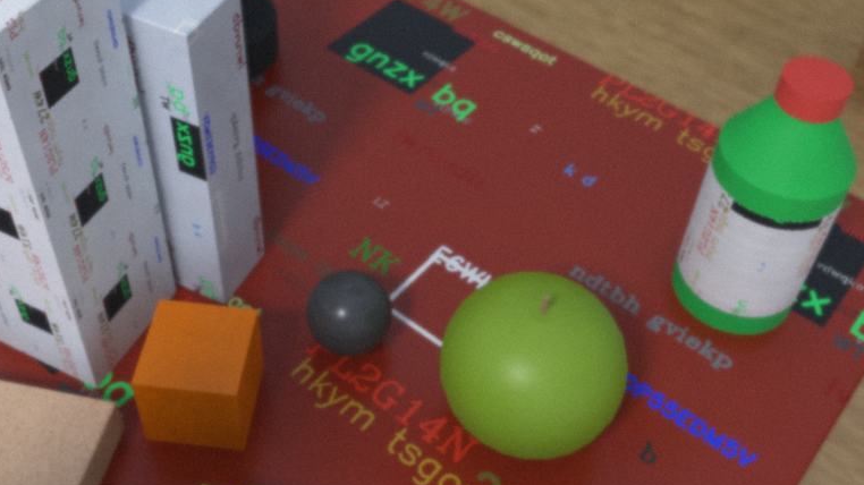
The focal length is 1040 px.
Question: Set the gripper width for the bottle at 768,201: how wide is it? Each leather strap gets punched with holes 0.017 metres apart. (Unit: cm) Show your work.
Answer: Distance ~ 48.4 cm
Edge pixels: (709, 164), (832, 223)
Size in the image = sqrt((832 - 709)**2 + (223 - 164)**2) = 136 px
Real size = distance * size in the image / focal length = 48.4 * 136 / 1040 = 6.3 cm
